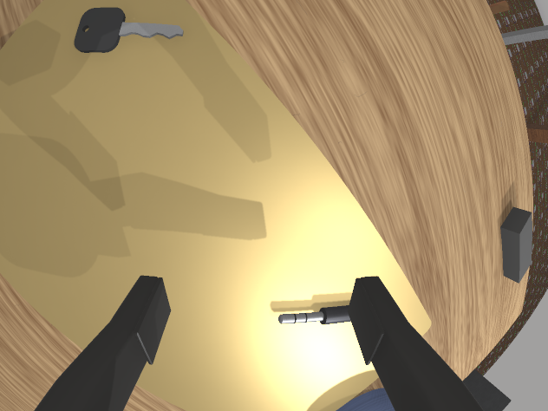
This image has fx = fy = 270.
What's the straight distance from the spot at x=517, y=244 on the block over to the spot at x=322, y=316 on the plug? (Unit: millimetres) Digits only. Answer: 244
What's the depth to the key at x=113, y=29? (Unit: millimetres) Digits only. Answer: 97
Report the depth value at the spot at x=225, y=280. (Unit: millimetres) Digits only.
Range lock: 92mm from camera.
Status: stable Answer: 92
